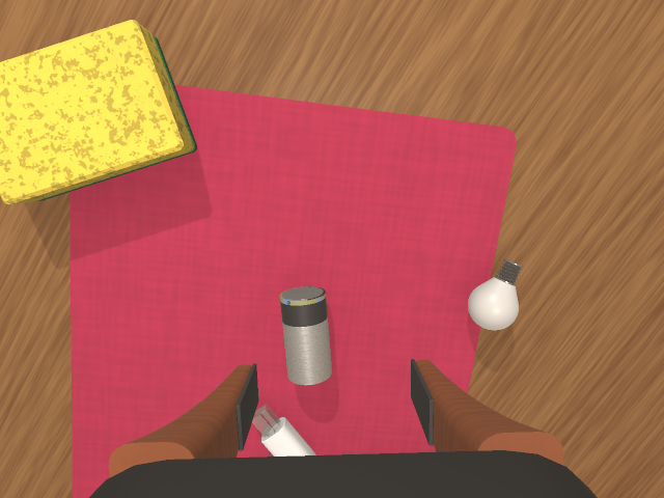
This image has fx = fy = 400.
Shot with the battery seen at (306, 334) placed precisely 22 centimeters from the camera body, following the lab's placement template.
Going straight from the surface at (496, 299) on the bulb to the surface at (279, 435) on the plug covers 15 centimeters.
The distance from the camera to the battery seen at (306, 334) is 22 centimeters.
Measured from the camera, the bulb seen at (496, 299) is 22 centimeters away.
